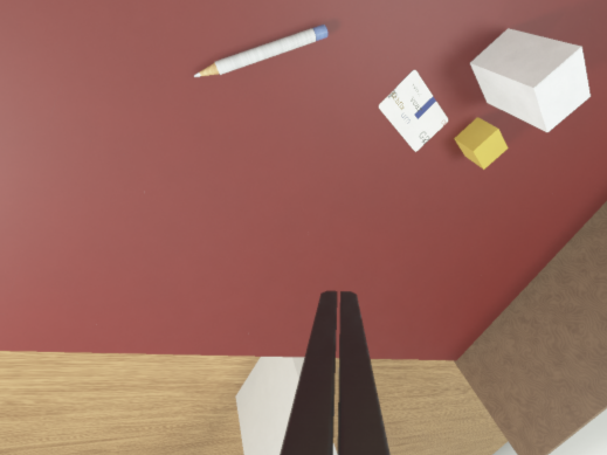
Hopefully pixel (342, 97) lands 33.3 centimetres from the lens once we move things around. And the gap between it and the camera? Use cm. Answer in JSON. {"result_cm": 36.3}
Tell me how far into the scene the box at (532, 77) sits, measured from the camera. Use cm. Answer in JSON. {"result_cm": 31}
